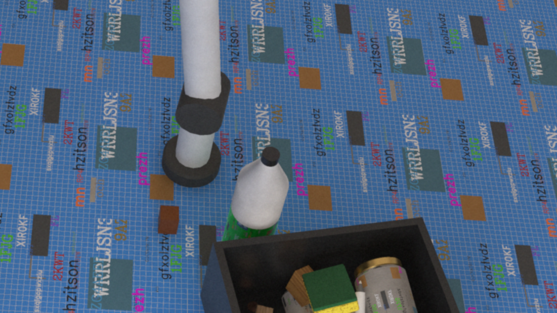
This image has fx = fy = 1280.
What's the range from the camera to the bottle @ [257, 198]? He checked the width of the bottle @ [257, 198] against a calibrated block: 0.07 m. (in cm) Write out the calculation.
Actual size: about 7.0 cm, as given
Opposite edges: (234, 190), (283, 203)
Size in the image = sqrt((283 - 234)^2 + (203 - 190)^2) = 51 px
Depth = focal length * actual size / size in the image = 1280 * 7.0 / 51 = 175.7 cm
